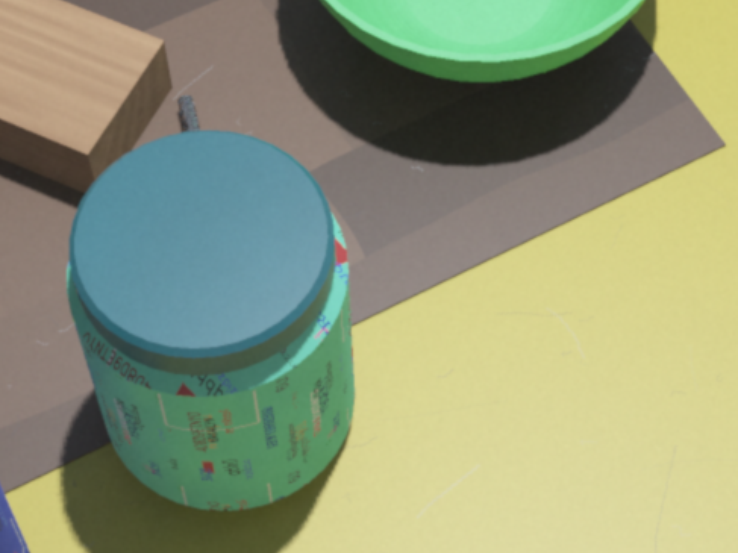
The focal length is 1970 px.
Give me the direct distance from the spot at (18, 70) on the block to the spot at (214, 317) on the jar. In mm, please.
about 187 millimeters
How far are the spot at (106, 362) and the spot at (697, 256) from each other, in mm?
about 230 millimeters
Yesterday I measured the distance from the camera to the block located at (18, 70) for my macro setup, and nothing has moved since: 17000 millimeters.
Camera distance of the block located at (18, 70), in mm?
It looks closer to 708 millimeters, so I'd double-check that 17000 millimeters.
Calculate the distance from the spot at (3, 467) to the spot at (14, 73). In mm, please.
about 145 millimeters
